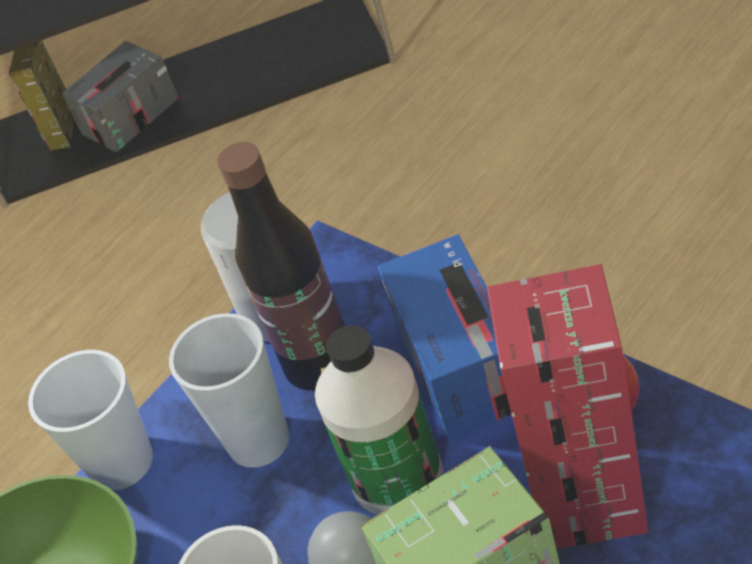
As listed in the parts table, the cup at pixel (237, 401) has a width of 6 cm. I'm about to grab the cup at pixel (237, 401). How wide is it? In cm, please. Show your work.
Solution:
Real size ≈ 6.0 cm, as given
There's nothing to calculate: the width is 6.0 cm.
